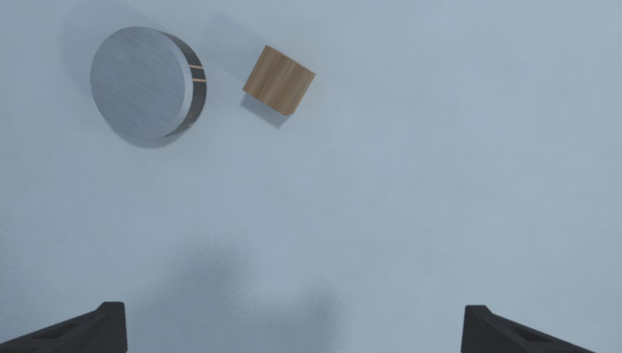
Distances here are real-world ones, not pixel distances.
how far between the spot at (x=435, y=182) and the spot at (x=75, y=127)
12.5 inches
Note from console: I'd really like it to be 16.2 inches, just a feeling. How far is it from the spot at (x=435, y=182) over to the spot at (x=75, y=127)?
12.5 inches
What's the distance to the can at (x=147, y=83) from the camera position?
11.6 inches
